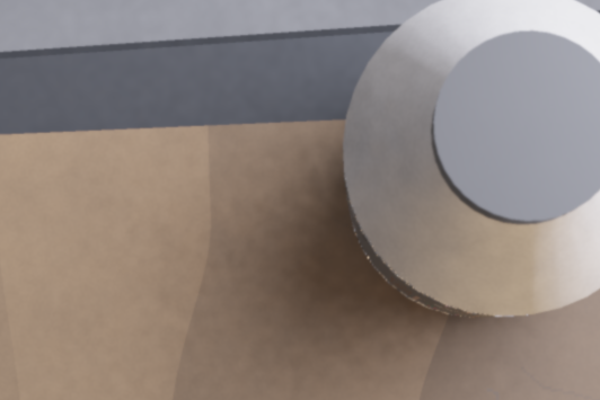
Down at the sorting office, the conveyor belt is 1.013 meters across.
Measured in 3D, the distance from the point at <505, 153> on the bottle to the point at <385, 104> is 0.04 meters.
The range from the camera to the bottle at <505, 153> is 0.3 meters.
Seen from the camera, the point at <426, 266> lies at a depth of 0.337 meters.
